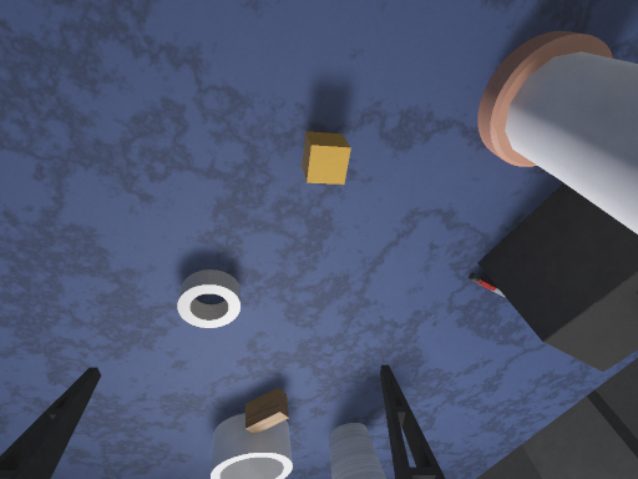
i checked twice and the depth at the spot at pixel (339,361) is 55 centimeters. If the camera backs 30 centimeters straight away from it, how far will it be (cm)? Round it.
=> 85 centimeters
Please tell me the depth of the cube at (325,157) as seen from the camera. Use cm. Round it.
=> About 31 centimeters
